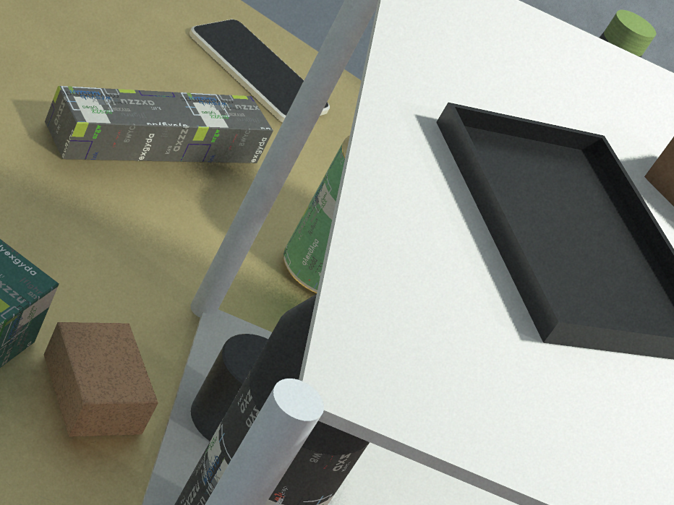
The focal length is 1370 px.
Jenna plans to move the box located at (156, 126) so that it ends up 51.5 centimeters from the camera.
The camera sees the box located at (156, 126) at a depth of 108.3 centimeters.
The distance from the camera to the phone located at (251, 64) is 127.2 centimeters.
